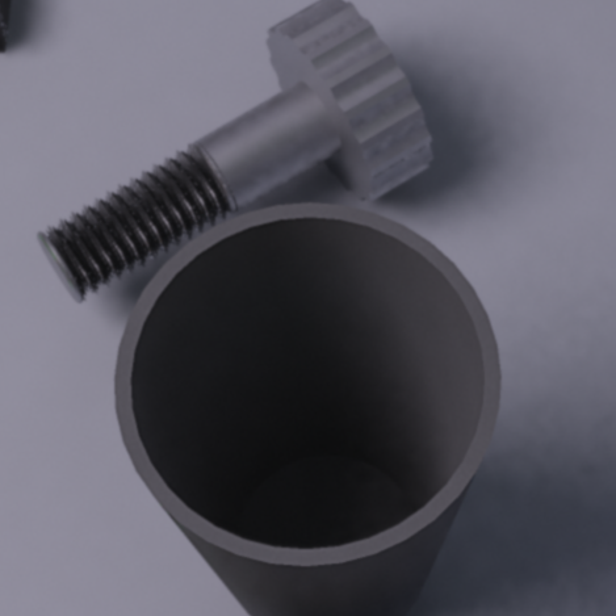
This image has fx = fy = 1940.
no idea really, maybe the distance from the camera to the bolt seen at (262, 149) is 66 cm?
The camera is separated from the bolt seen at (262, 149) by 46 cm.
